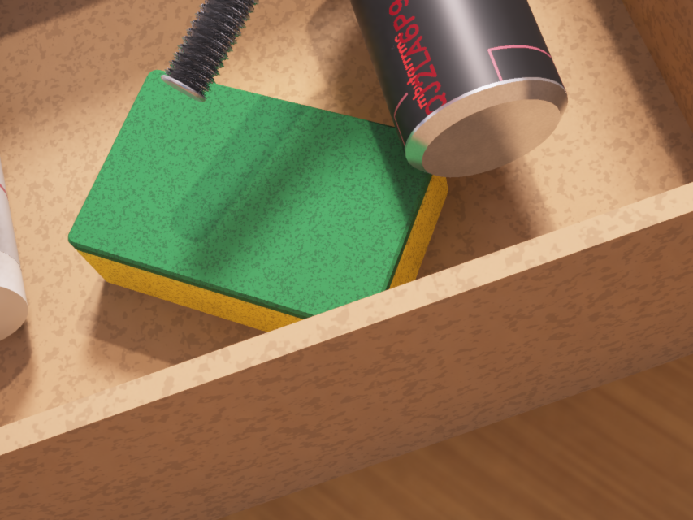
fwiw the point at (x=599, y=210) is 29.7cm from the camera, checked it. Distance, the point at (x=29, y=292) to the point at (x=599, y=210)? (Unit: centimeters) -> The Euclidean distance from the point at (x=29, y=292) to the point at (x=599, y=210) measures 16.6cm.
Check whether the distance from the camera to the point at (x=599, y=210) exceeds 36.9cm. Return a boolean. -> false
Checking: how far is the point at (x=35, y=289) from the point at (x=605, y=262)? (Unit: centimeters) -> The direct distance between the point at (x=35, y=289) and the point at (x=605, y=262) works out to 18cm.
